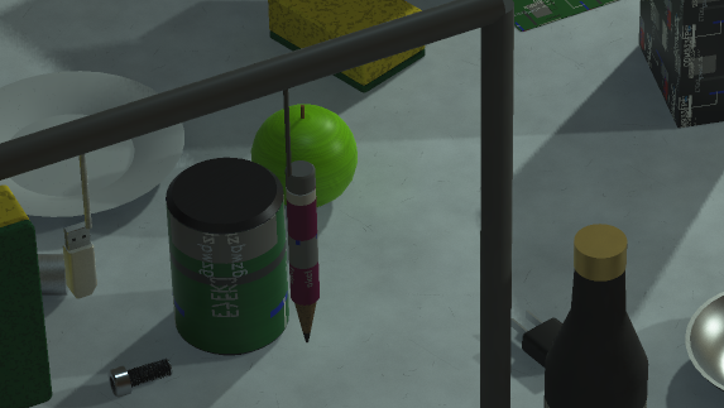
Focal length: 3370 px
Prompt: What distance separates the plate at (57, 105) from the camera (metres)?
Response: 2.36 m

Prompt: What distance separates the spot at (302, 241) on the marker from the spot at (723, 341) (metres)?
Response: 0.49 m

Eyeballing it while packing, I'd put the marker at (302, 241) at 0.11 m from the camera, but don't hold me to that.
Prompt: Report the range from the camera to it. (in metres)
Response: 1.75 m

